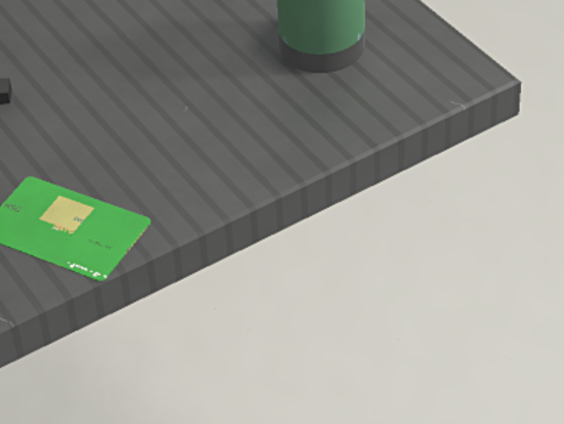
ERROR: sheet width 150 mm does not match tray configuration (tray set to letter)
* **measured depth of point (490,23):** 2536 mm
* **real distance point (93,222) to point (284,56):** 177 mm
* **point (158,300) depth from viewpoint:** 2164 mm
